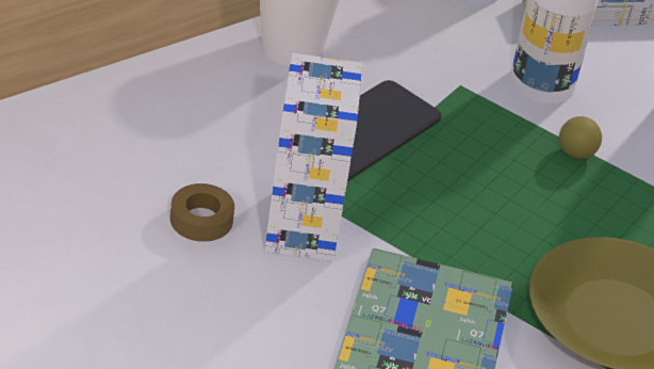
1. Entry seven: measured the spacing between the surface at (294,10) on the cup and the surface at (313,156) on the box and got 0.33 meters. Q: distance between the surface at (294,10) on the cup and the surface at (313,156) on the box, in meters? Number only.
0.33
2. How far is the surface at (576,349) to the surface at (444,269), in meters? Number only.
0.17
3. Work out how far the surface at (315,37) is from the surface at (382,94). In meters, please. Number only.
0.11
